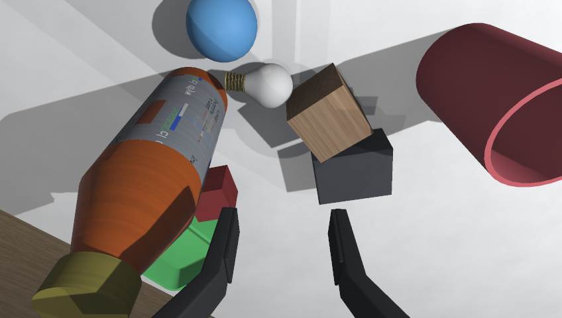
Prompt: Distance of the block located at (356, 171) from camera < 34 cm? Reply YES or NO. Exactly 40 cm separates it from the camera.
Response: NO.

